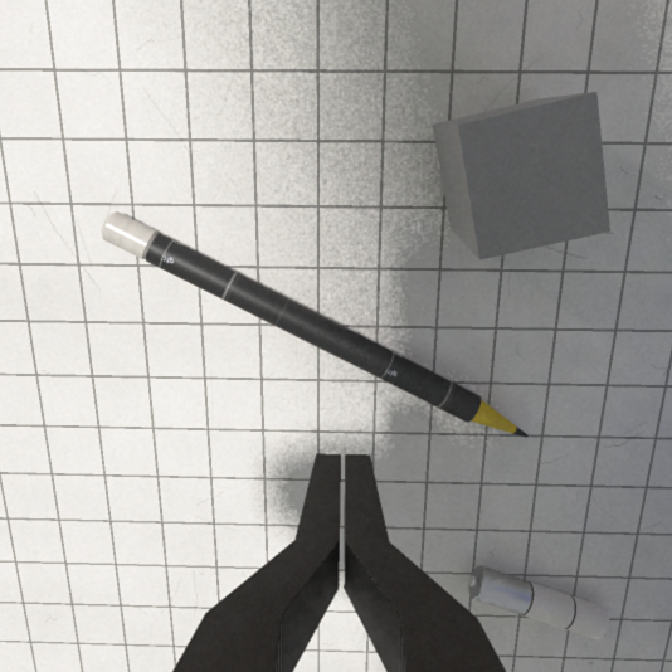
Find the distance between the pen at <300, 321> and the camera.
17.4 cm
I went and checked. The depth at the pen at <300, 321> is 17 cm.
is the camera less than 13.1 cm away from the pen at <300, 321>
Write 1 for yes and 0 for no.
0
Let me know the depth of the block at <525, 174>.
12.5 cm
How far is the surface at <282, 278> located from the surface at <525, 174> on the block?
7.4 cm
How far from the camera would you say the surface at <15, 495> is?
19.9 cm
